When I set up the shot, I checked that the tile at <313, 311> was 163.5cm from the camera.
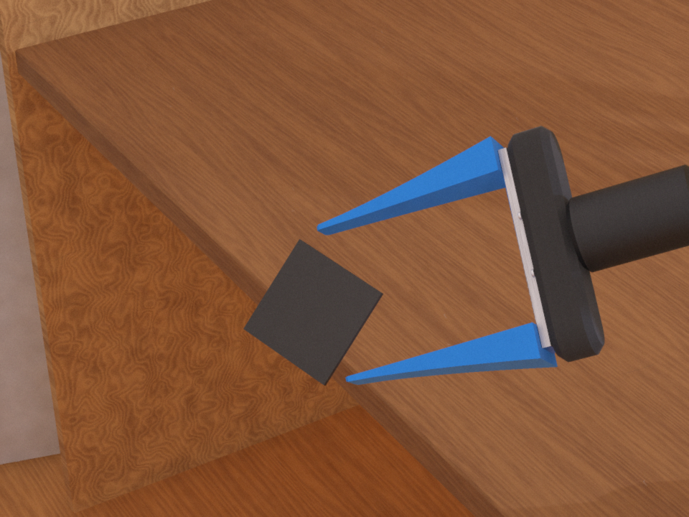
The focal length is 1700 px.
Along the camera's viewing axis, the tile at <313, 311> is 163.5cm out.
